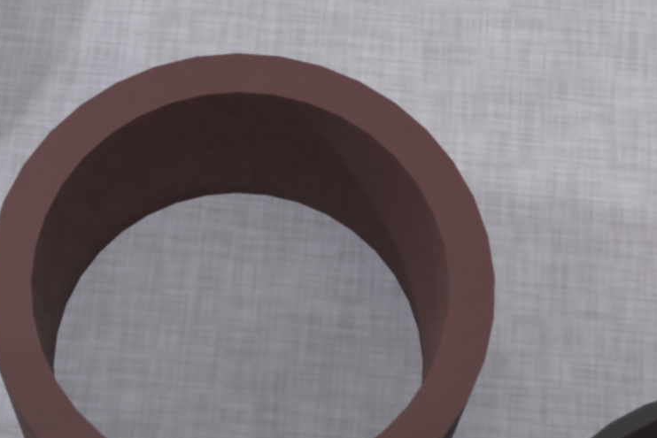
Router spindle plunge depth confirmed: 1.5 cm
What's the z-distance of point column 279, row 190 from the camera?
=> 38.2 cm.
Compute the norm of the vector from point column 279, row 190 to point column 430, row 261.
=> 4.8 cm.
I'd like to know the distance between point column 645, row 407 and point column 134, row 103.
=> 11.3 cm.
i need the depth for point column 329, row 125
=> 34.6 cm.
